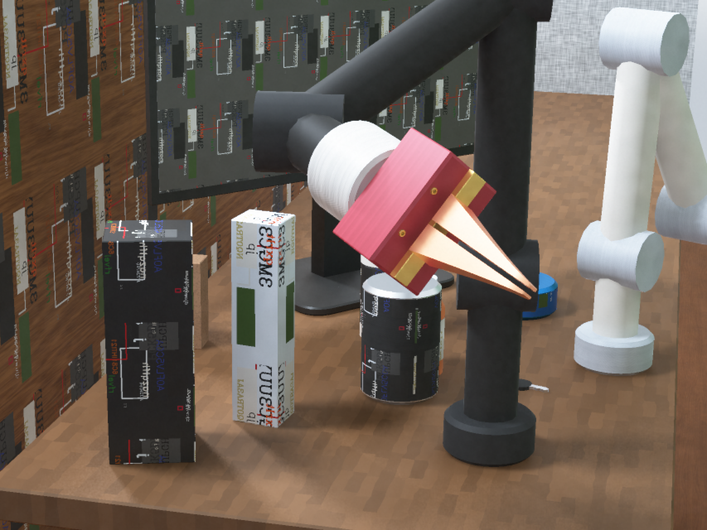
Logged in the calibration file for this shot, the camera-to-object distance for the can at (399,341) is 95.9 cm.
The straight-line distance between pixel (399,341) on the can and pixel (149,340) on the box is 18.3 cm.
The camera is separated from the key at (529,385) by 100.7 cm.
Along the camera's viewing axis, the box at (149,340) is 85.6 cm out.
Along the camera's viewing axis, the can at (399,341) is 95.9 cm out.
